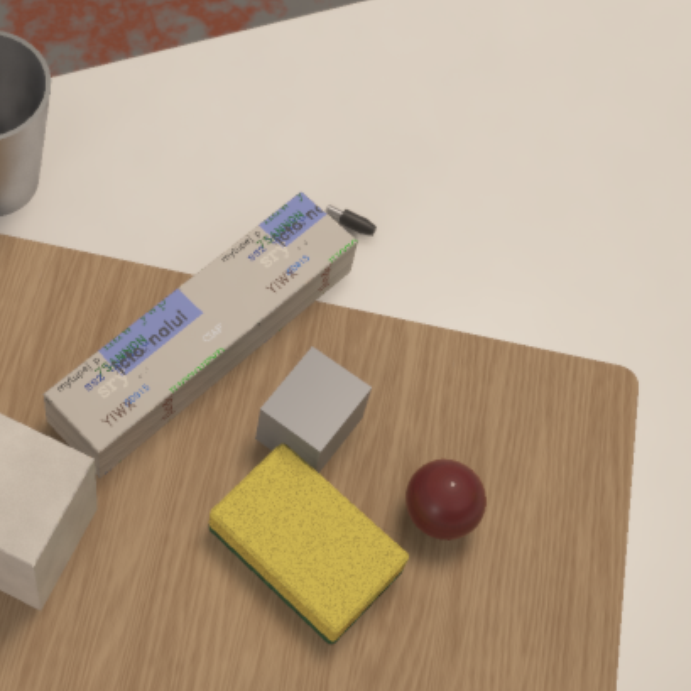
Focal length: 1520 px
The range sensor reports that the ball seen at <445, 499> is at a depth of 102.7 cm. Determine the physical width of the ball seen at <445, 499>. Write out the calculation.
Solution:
Distance from the camera ≈ 102.7 cm (your figure)
Edge pixels: (406, 500), (485, 500)
Size in pixels = 485 − 406 = 79 px
Real size = distance from the camera × size in pixels ÷ focal length = 102.7 × 79 ÷ 1520 = 5.3 cm
